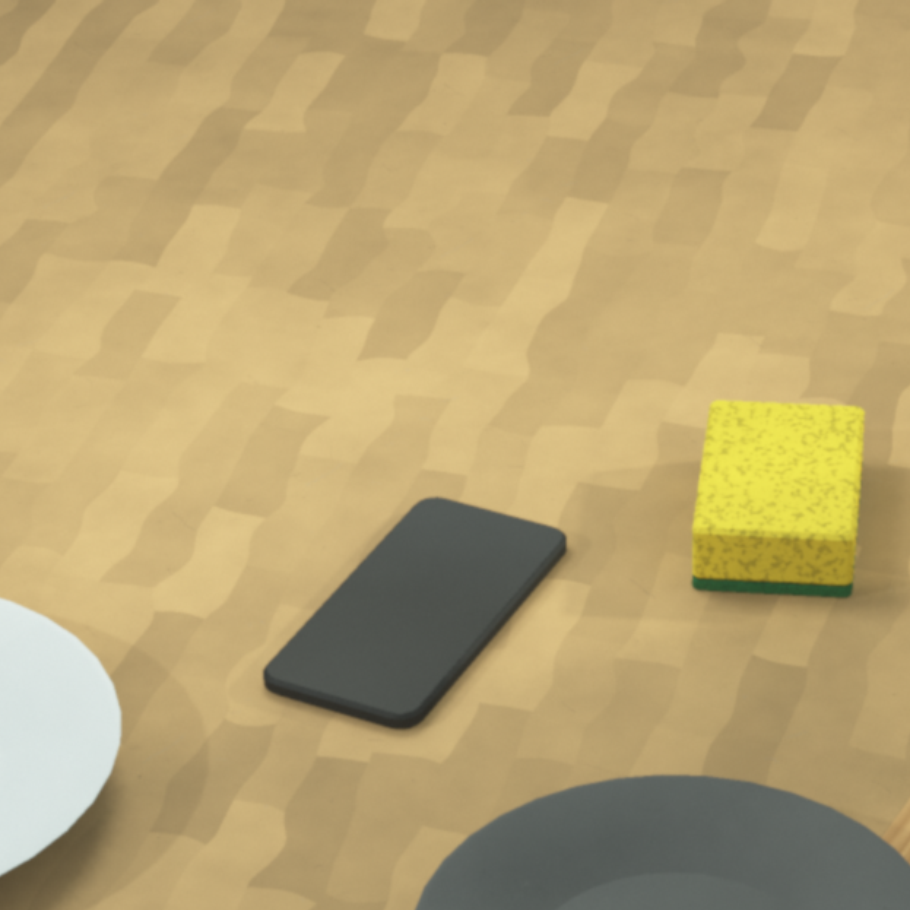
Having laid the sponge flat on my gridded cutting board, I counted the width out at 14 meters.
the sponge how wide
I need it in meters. About 0.07 meters, going by the photo. Is 14 meters a typo?
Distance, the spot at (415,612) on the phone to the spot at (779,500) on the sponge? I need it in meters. about 0.17 meters
